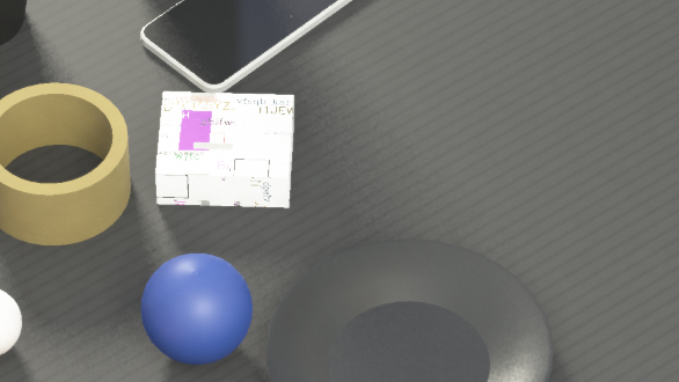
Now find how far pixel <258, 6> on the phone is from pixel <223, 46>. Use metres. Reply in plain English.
roughly 0.04 meters
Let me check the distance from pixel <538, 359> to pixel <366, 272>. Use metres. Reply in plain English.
roughly 0.13 meters
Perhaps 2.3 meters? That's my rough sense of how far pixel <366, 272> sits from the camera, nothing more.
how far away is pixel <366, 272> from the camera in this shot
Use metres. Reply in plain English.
Pixel <366, 272> sits about 2.37 meters away.
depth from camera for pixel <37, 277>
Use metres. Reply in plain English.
The camera is 2.39 meters from pixel <37, 277>.
